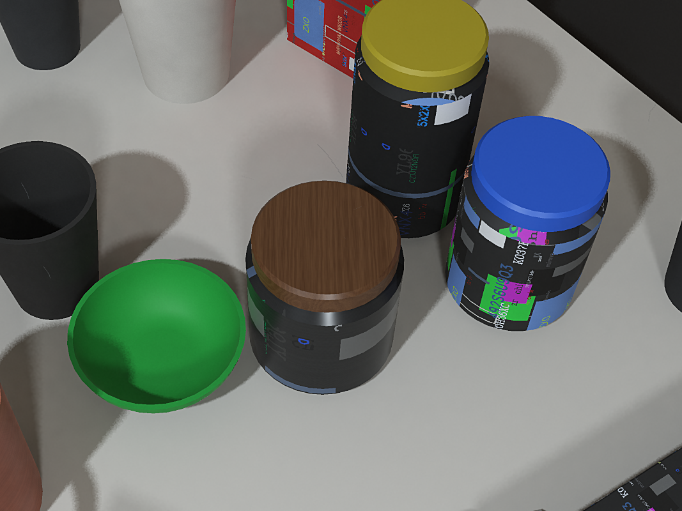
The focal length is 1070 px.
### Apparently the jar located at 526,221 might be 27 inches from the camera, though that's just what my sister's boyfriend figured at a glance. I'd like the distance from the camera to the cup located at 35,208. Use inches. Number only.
24

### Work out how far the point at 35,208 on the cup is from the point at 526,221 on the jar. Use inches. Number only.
10.9

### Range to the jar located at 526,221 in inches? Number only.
21.3

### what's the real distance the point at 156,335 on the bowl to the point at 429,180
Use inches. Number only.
7

